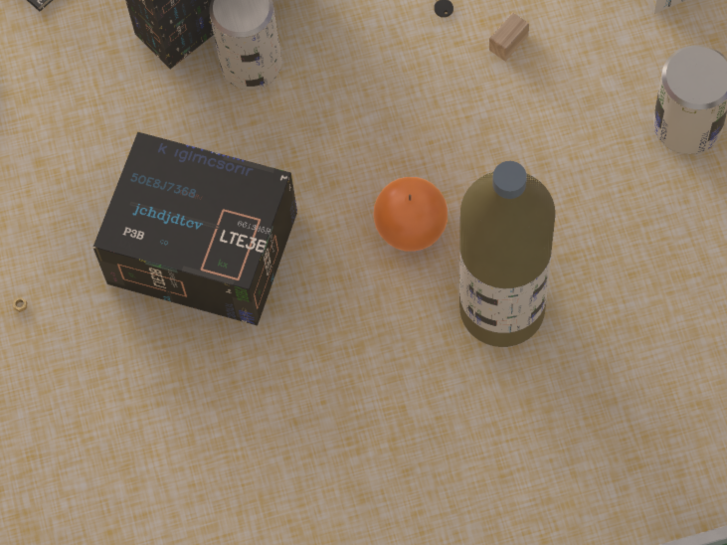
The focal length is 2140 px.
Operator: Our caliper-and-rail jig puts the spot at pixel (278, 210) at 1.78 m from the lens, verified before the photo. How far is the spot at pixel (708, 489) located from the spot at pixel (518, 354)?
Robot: 0.2 m
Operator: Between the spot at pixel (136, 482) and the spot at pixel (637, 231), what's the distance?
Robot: 0.48 m
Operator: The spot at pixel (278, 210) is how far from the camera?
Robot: 1.78 m
